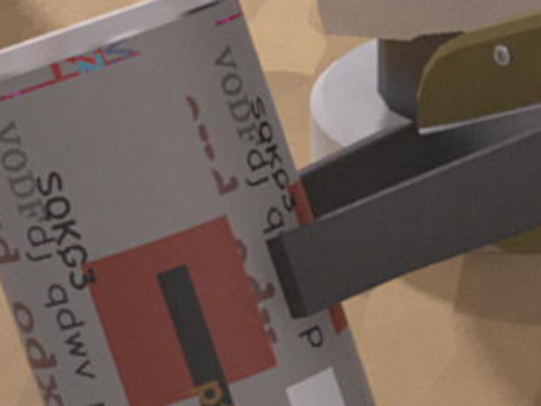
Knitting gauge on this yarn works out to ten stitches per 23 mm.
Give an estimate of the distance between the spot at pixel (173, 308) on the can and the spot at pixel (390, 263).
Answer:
About 48 mm, straight-line.
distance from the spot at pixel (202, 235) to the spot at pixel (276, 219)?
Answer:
About 18 mm, straight-line.
